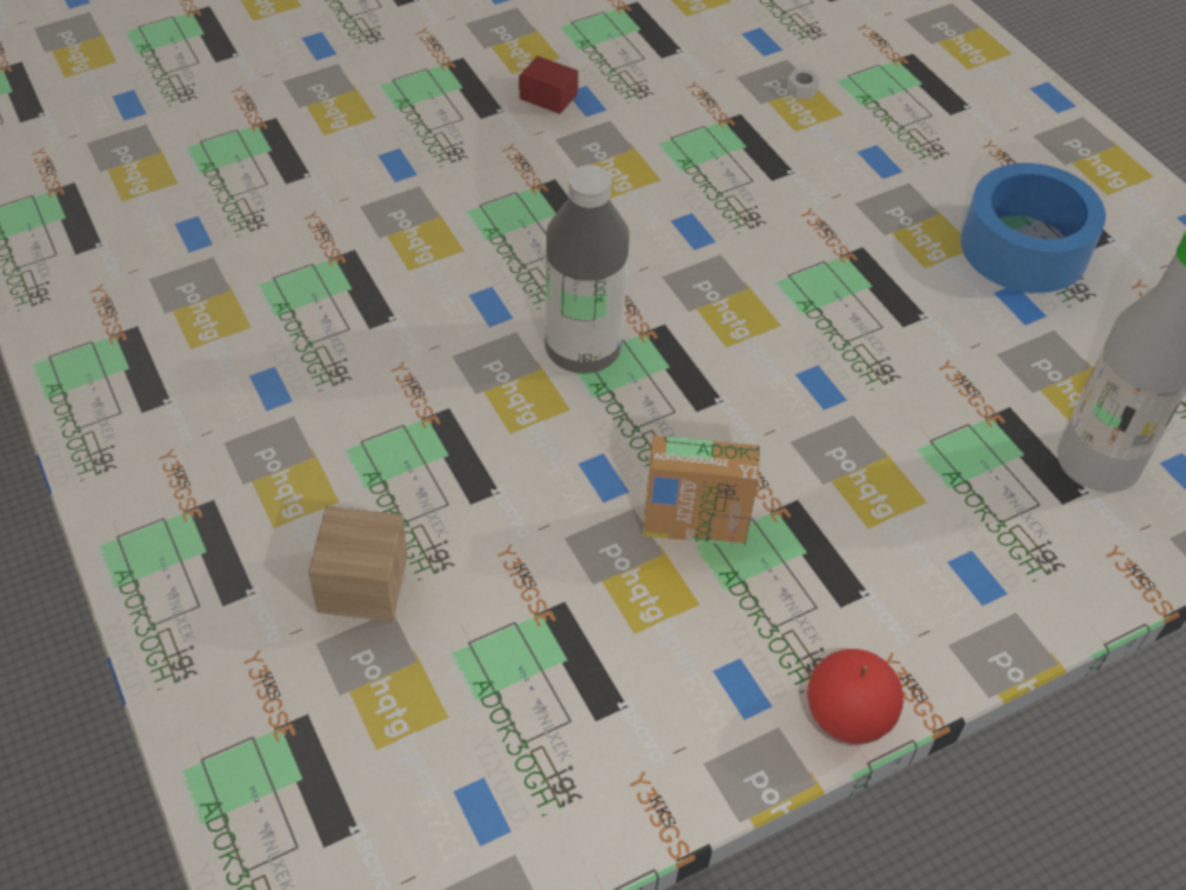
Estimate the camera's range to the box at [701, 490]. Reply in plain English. It's 99.6cm away.
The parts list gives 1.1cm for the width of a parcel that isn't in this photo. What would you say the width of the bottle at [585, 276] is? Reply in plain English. 5.9cm, roughly.
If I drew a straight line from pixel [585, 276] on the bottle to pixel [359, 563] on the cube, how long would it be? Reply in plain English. Roughly 26.6cm.
